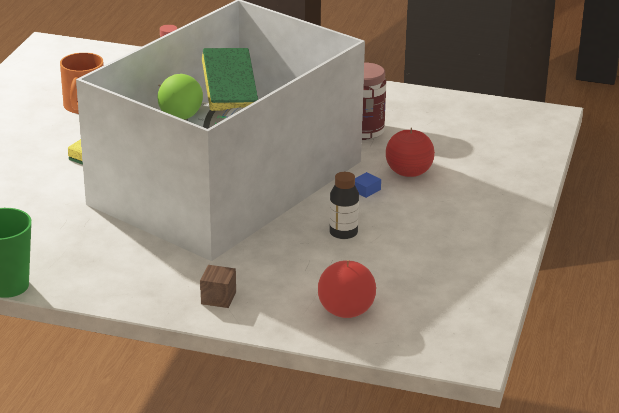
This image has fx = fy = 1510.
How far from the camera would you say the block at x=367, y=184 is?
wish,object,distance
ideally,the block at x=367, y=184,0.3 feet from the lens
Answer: 7.9 feet.
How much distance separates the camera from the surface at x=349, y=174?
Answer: 7.4 feet.
